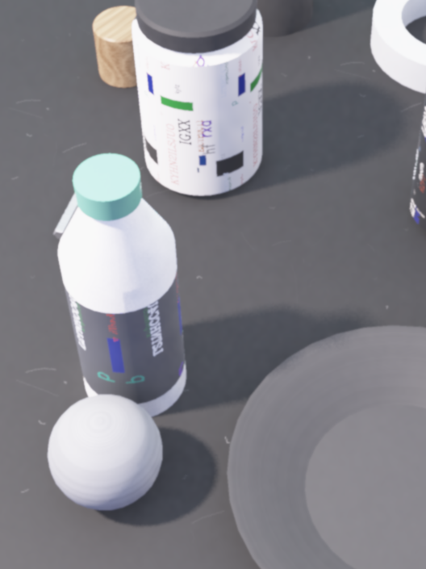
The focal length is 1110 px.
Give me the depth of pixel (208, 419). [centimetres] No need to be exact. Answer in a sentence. I'd say 60 cm.
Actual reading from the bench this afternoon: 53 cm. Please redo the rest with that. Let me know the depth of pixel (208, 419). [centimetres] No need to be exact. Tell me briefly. From what you told me, 53 cm.
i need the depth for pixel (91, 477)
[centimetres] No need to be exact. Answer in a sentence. The camera is 47 cm from pixel (91, 477).
